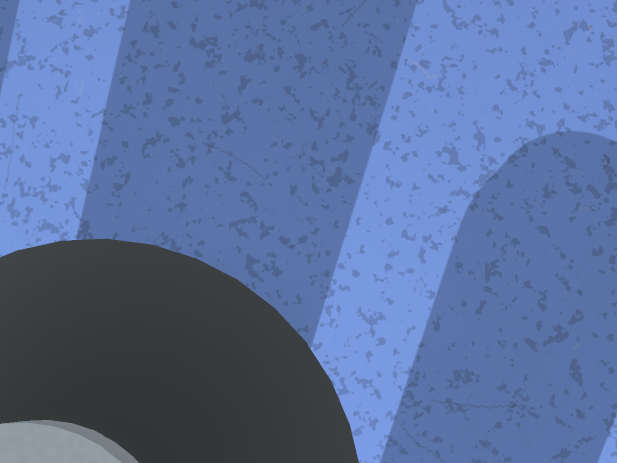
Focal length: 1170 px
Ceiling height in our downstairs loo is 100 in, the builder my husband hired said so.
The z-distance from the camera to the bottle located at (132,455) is 5 in.
